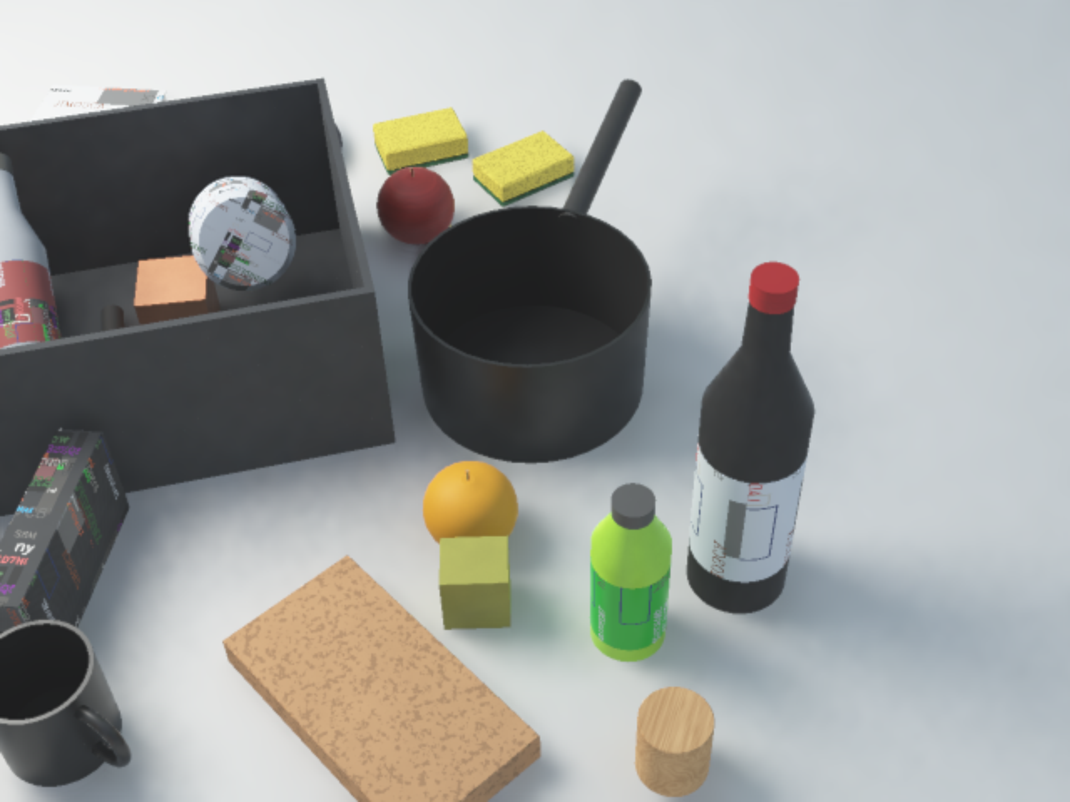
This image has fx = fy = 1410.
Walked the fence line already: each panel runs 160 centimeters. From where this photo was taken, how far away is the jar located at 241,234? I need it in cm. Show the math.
Real span ≈ 8.5 cm
Edges: (191, 233), (295, 233)
Apparent span = 295 − 191 = 104 px
Distance from the camera = focal length × real span ÷ apparent span = 1410 × 8.5 ÷ 104 = 115.2 cm
